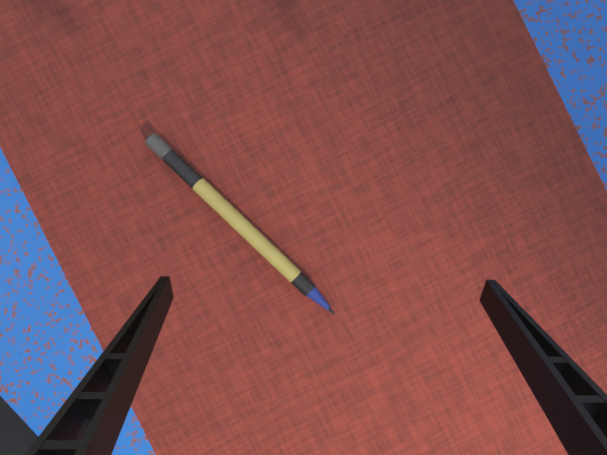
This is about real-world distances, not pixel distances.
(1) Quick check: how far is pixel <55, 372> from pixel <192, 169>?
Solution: About 14 centimeters.
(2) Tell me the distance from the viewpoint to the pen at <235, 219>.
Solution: About 21 centimeters.
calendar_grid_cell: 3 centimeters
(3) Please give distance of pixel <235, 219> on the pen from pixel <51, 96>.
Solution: About 13 centimeters.
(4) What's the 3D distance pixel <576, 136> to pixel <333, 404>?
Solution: About 21 centimeters.
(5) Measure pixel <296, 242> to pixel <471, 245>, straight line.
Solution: About 10 centimeters.
